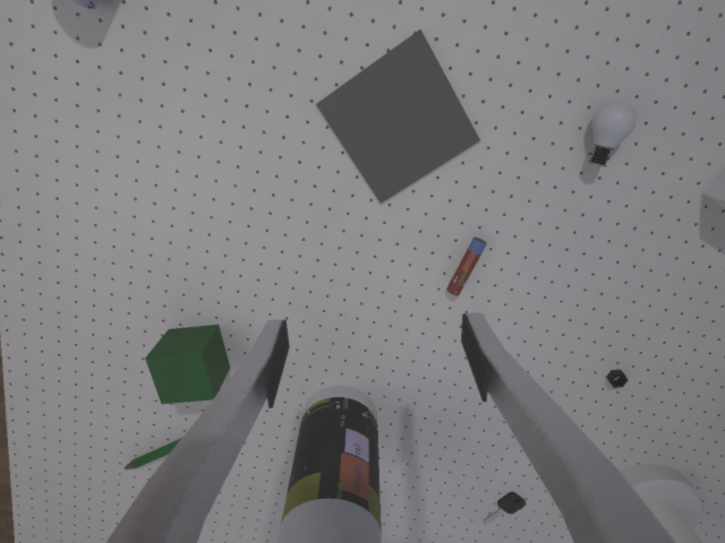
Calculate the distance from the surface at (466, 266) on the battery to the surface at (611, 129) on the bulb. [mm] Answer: 122mm
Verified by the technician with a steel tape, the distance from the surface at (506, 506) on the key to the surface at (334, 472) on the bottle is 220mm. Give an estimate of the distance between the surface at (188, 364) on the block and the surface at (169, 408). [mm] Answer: 93mm
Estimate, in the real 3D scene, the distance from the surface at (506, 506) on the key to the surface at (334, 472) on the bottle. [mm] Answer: 220mm
